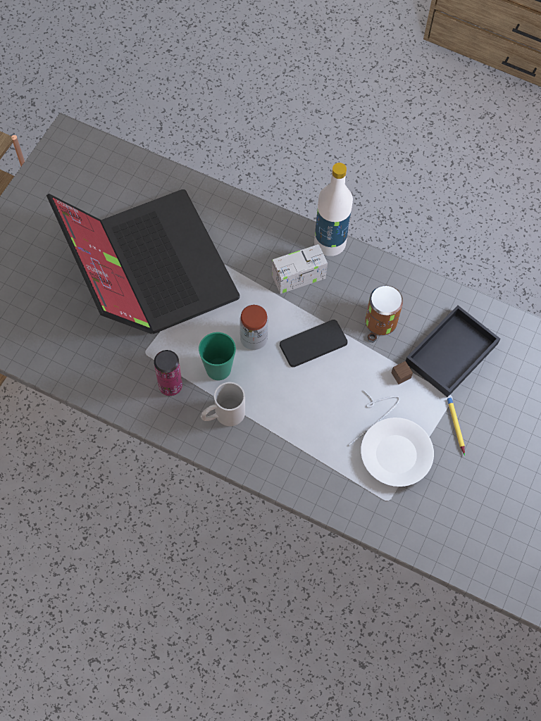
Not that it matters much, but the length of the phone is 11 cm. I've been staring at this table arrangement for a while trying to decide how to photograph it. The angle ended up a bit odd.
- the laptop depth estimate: 192 cm.
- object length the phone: 11 cm.
